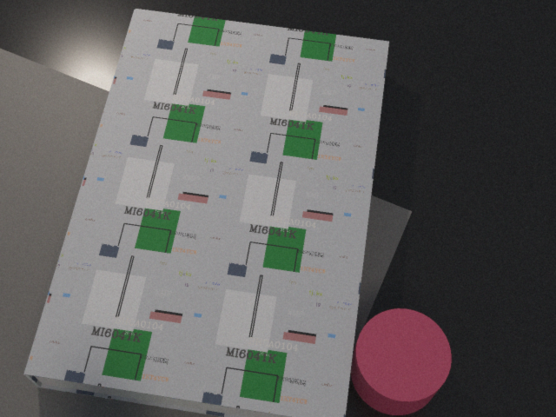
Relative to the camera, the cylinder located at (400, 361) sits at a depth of 0.414m.
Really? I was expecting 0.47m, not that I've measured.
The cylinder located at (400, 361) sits 0.414m from the camera.
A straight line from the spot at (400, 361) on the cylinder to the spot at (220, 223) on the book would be 0.126m long.
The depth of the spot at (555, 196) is 0.496m.
